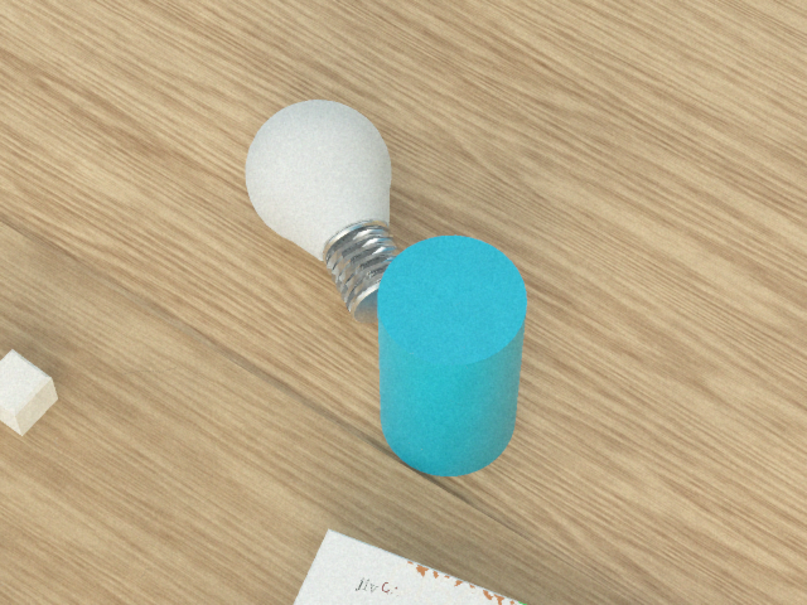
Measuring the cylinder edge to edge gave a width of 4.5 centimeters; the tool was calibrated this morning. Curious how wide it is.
4.5 centimeters
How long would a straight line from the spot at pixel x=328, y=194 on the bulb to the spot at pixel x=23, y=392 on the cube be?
12.2 centimeters
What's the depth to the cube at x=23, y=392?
72.1 centimeters
